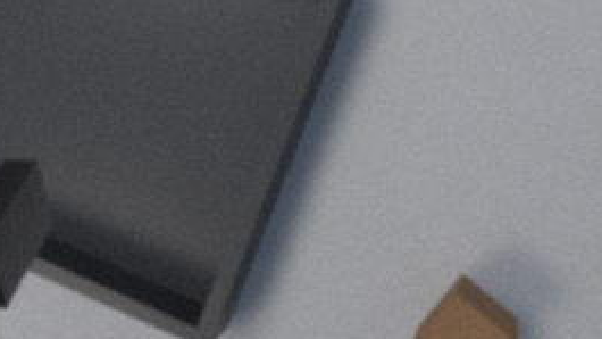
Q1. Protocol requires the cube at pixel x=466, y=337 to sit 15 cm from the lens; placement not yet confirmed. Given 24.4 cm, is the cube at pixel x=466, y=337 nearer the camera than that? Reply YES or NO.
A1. NO

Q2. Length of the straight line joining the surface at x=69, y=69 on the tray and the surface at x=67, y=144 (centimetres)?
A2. Around 2.9 cm, point to point.

